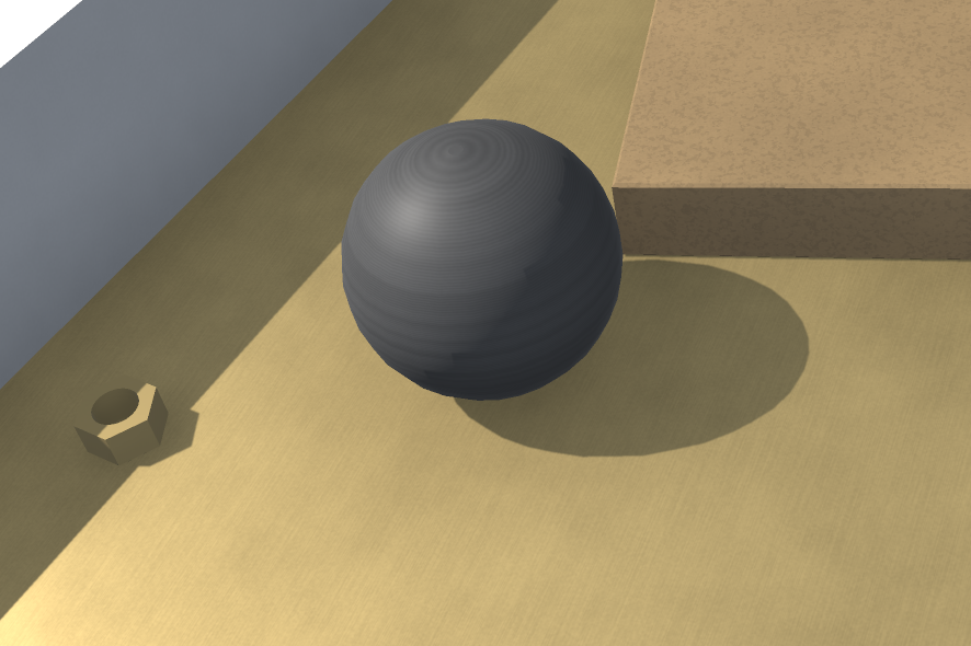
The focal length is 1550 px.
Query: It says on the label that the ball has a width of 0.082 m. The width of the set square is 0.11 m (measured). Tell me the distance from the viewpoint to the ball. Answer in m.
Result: The camera is 0.43 m from the ball.
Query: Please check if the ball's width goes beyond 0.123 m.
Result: no
